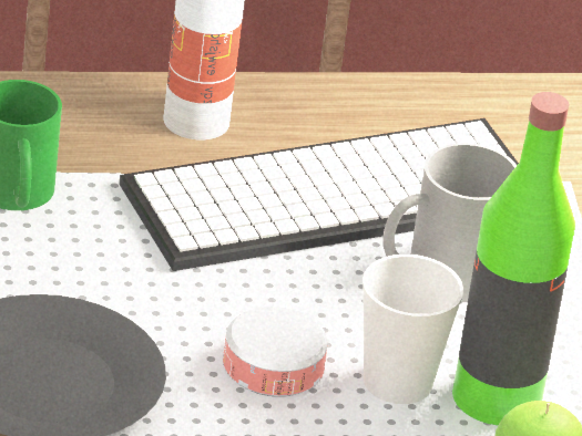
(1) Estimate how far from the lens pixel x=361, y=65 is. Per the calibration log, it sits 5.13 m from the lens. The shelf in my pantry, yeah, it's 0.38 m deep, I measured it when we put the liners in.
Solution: 5.13 m
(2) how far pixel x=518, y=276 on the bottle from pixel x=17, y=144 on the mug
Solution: About 0.48 m
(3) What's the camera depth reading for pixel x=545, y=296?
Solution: About 3.08 m
